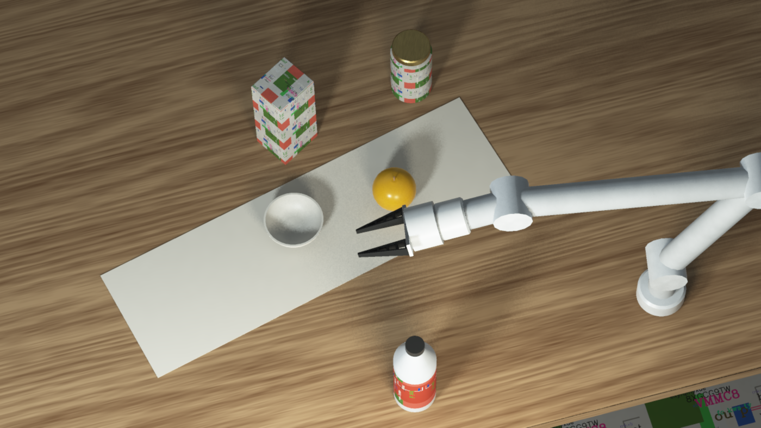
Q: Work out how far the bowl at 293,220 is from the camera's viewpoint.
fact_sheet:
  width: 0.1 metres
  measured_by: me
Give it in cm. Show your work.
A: Actual size ≈ 10.0 cm, as given
Edges: (263, 220), (323, 220)
Apparent size = 323 − 263 = 60 px
Focal length ≈ 2640 px
Depth = focal length × actual size ÷ apparent size = 2640 × 10.0 ÷ 60 = 440.0 cm
